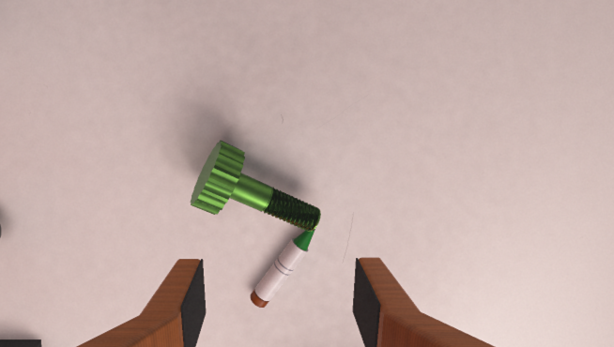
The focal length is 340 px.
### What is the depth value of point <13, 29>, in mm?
189 mm

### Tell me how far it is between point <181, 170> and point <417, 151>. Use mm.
188 mm

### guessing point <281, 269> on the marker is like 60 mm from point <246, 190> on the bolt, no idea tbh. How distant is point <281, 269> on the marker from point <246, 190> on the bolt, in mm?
88 mm

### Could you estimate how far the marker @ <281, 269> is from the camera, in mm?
280 mm

